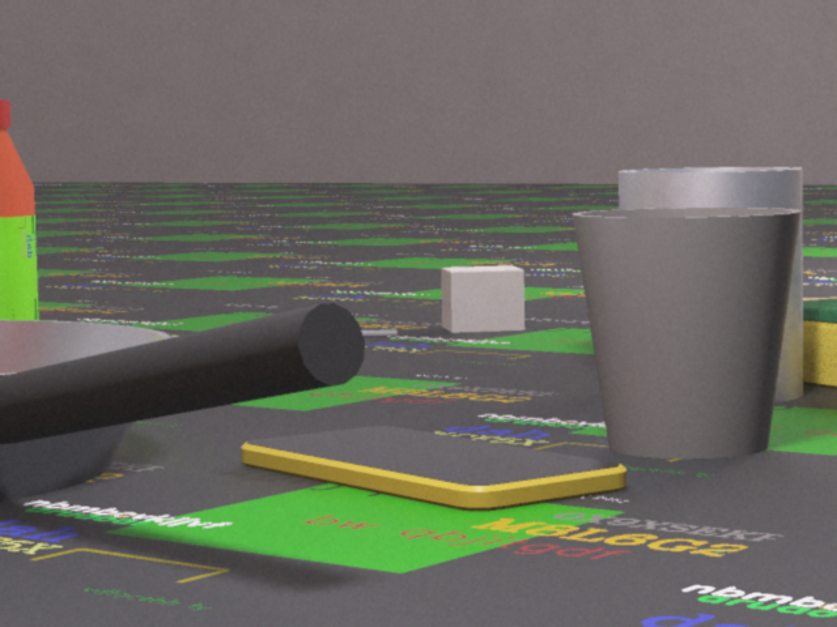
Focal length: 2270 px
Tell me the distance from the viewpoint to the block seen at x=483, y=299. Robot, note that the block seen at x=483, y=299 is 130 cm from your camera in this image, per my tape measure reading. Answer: 130 cm.
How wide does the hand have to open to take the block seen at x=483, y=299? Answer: 4.7 cm.
